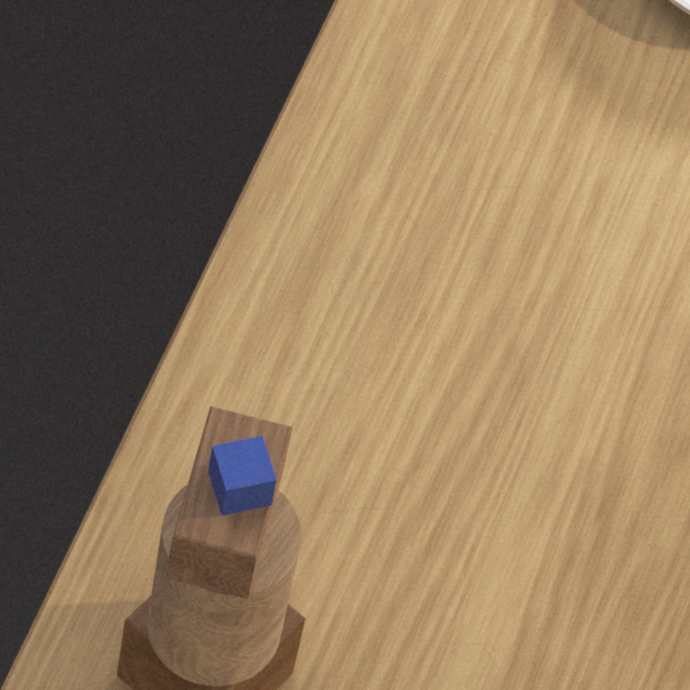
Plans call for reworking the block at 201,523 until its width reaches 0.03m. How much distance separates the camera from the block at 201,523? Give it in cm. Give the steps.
Actual size ≈ 3.5 cm
Opposite edges: (186, 490), (271, 514)
Size in pixels = √((271 − 186)² + (514 − 490)²) = 88 px
Focal length ≈ 4160 px
Depth = focal length × actual size ÷ size in pixels = 4160 × 3.5 ÷ 88 = 165.5 cm
